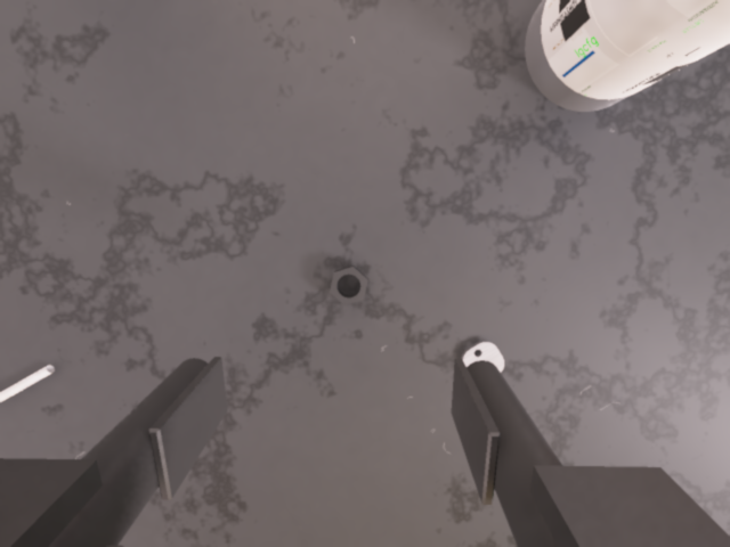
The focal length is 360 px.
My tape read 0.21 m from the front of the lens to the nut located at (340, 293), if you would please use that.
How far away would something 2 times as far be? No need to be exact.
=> 0.42 m
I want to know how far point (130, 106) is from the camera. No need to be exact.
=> 0.21 m
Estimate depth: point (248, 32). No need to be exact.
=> 0.2 m
